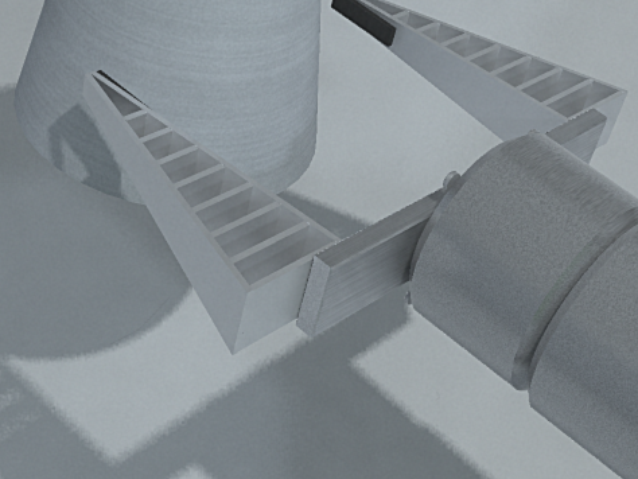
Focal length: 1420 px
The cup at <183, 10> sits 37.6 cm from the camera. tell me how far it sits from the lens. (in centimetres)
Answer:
37.6 cm
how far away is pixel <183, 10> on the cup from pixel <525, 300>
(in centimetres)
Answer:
approximately 12.1 cm
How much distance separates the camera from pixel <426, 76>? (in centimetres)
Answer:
approximately 42.6 cm
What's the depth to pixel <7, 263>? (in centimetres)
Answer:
approximately 57.1 cm
